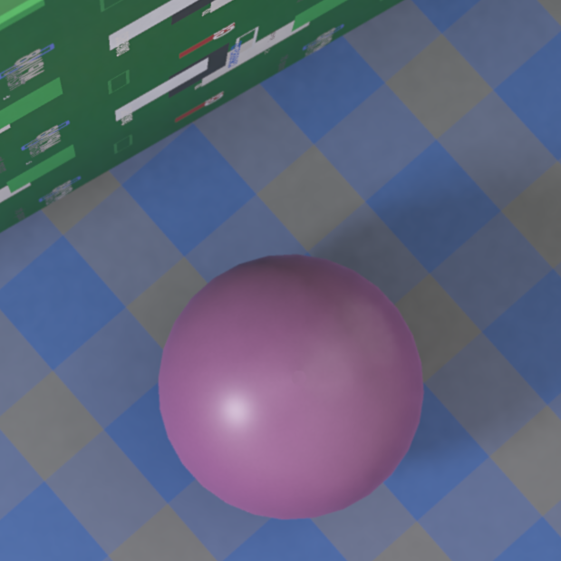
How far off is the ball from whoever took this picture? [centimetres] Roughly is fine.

about 45 centimetres

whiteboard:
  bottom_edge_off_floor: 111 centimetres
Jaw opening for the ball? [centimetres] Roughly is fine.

about 5 centimetres

